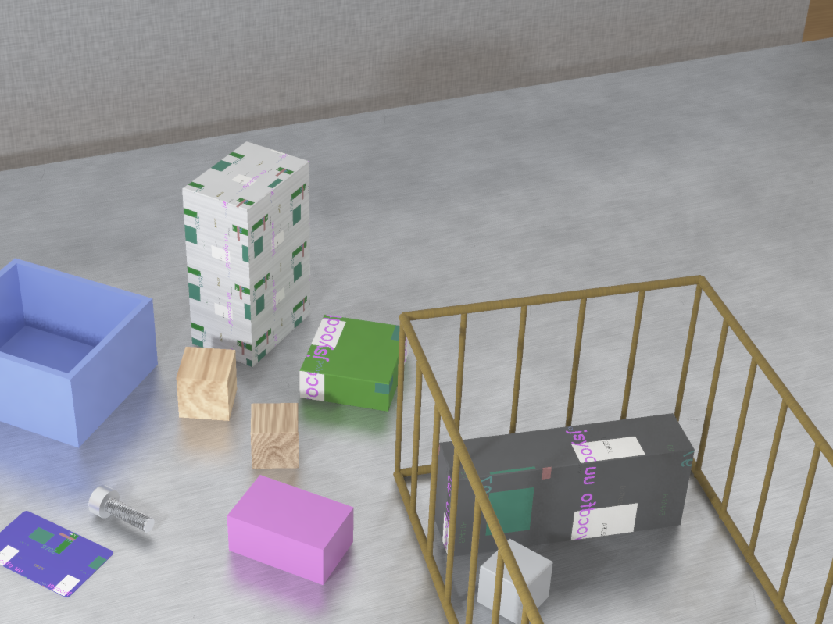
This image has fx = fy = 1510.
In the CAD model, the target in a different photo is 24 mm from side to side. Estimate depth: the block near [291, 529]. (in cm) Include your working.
Actual span ≈ 6.0 cm
Edge pixels: (275, 567), (304, 490)
Apparent span = √((304 - 275)² + (567 - 490)²) = 82 px
Distance from the camera = focal length · actual span / apparent span = 1510 · 6.0 / 82 = 110.5 cm
